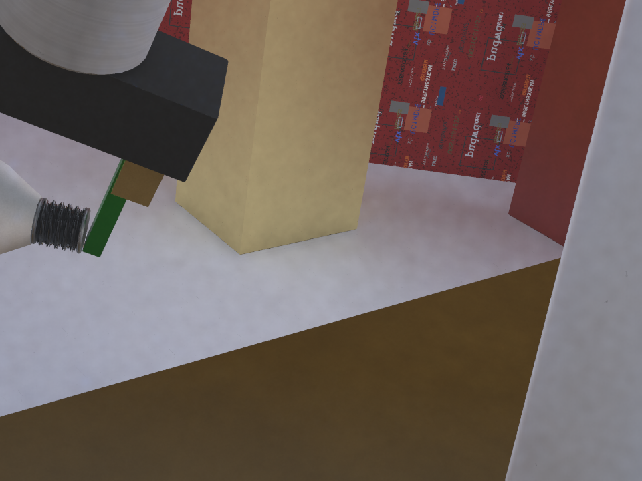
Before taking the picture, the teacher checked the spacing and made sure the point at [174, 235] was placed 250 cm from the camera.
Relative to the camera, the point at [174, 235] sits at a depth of 250 cm.
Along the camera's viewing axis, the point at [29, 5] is 41 cm out.
